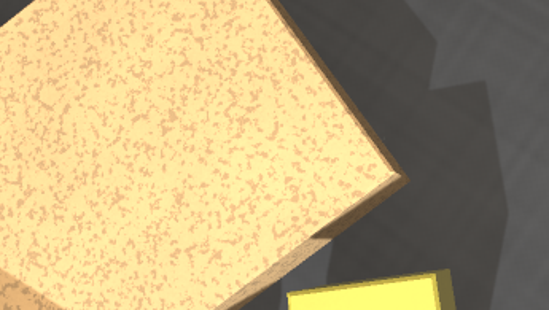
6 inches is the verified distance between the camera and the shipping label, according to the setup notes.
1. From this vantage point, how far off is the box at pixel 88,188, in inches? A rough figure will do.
~8 inches
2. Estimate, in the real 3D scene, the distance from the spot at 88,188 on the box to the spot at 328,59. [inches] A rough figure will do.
~3 inches
